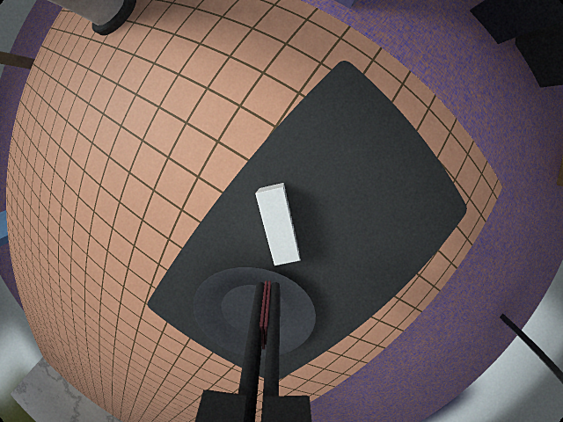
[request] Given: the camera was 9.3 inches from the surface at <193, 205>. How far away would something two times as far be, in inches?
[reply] 18.6
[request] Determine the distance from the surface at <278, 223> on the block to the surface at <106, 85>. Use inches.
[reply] 11.9
